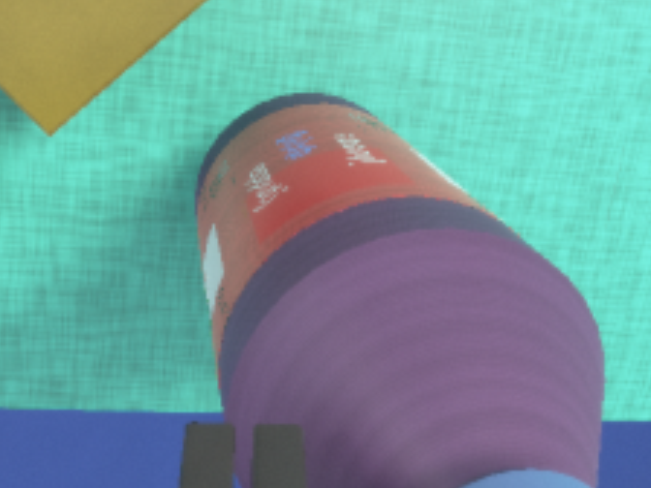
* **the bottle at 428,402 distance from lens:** 10.3 cm
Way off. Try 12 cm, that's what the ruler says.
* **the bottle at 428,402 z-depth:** 12 cm
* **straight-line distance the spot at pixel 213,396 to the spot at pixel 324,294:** 16.5 cm
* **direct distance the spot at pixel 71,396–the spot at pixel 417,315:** 18.6 cm
